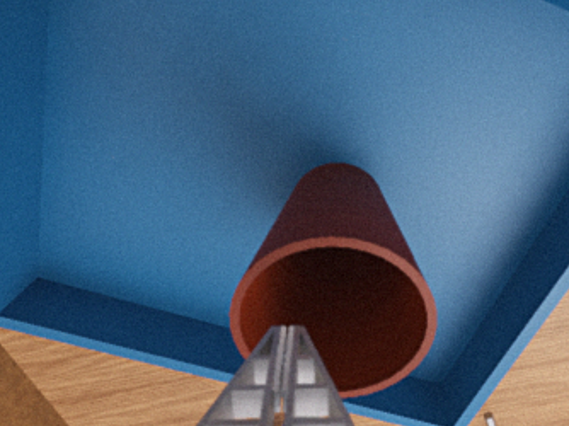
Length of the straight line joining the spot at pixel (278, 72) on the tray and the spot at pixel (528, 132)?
11.6 centimeters.
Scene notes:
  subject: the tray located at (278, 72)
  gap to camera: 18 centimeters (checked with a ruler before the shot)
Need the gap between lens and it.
18 centimeters.
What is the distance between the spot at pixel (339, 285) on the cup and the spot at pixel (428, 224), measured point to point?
5.6 centimeters.
